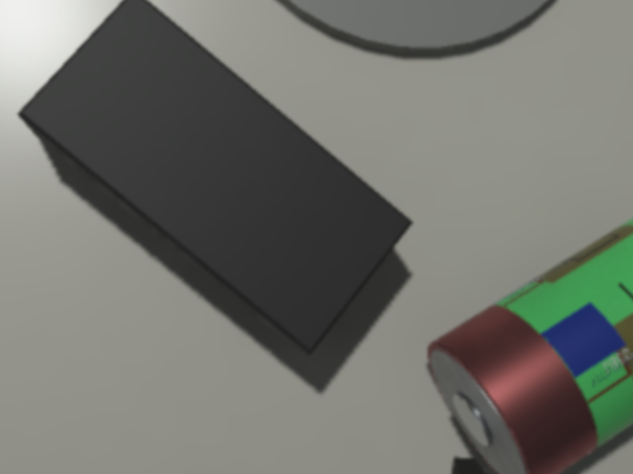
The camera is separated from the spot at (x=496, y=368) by 141 millimetres.
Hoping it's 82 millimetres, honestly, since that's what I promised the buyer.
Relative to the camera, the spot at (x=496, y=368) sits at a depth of 141 millimetres.
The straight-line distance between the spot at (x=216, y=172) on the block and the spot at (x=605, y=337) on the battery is 77 millimetres.
